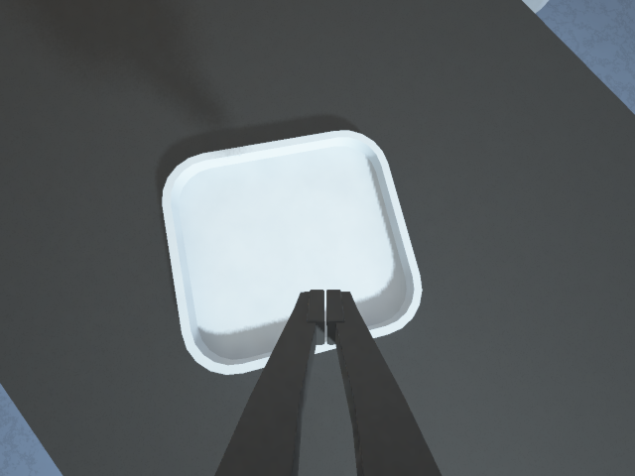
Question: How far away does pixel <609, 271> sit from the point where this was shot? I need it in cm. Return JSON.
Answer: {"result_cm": 28.8}

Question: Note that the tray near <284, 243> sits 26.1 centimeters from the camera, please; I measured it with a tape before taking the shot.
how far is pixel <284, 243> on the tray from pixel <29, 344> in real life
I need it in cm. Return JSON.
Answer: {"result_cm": 22.9}

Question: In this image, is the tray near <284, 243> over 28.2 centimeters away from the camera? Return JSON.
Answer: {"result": false}

